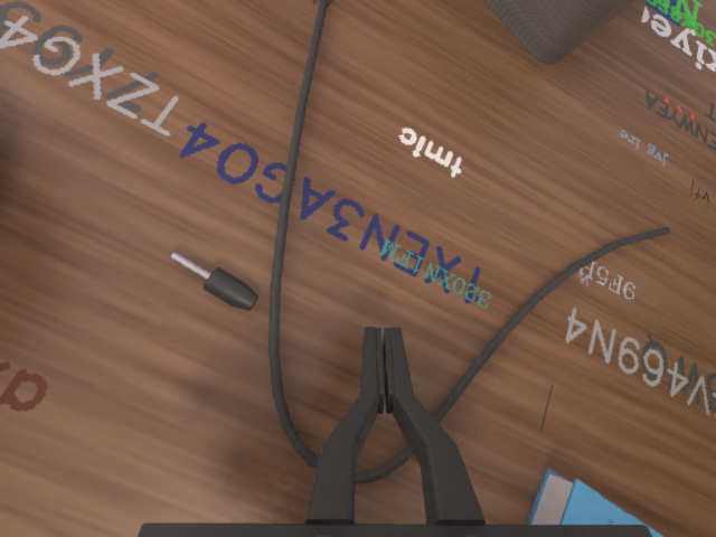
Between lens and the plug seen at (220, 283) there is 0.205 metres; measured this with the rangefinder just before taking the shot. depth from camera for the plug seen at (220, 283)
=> No need to estimate: it's 0.205 metres.
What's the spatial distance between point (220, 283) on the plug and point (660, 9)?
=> Straight line: 0.493 metres.
